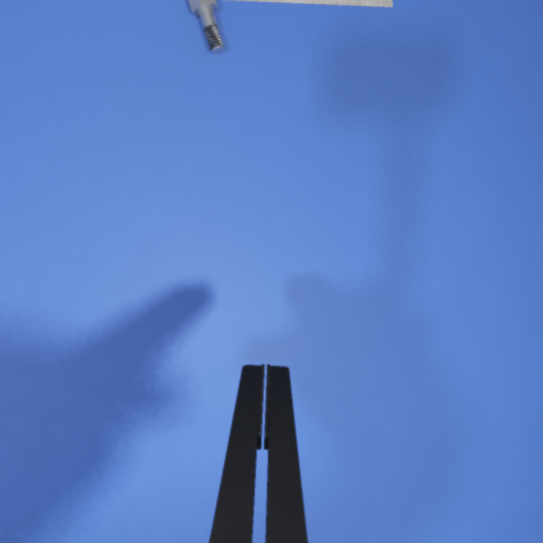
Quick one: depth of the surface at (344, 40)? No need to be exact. ~9 inches
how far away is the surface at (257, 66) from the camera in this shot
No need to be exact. ~8 inches
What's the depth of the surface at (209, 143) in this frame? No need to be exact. ~8 inches
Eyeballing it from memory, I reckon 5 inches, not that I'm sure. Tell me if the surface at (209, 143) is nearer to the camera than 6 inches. no
